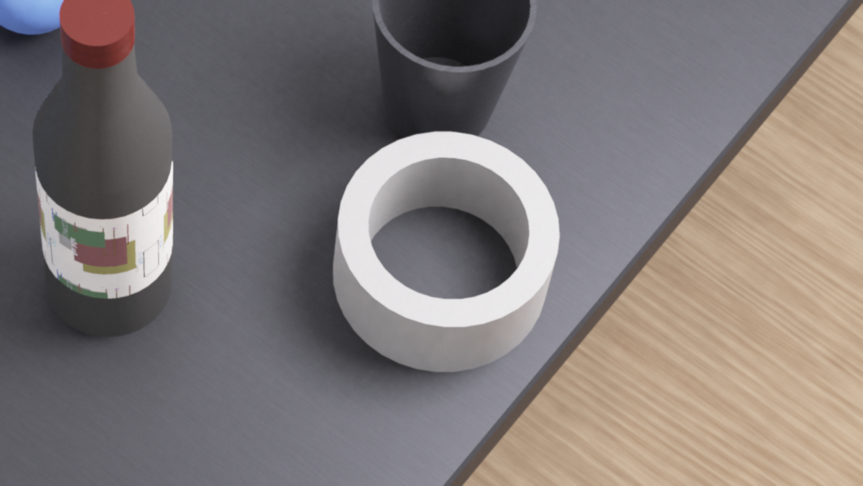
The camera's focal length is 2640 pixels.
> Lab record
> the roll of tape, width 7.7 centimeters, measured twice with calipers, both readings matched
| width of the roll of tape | 7.7 centimeters. |
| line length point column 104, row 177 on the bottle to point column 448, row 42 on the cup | 19.7 centimeters. |
